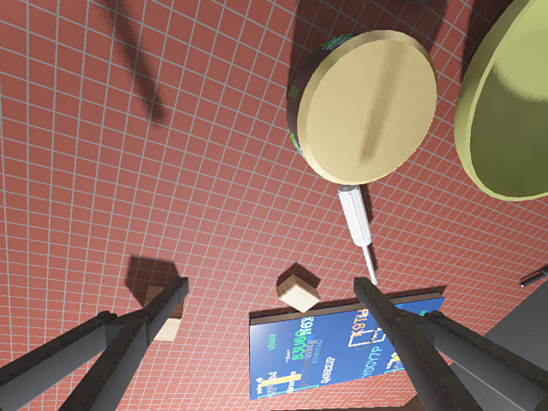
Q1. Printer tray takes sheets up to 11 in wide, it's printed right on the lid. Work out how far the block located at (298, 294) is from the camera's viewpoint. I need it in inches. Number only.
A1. 9.7

